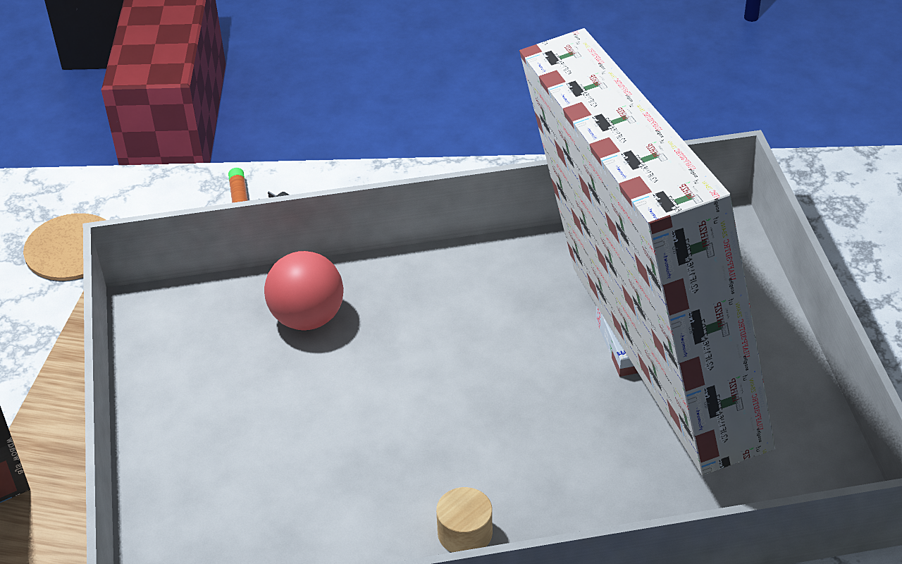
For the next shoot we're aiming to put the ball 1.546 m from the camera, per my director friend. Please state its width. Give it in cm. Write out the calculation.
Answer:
Depth ≈ 127.1 cm
Opposite edges: (264, 290), (343, 290)
Apparent size = 343 - 264 = 79 px
Focal length ≈ 1530 px
Real size = depth × apparent size / focal length = 127.1 × 79 / 1530 = 6.6 cm
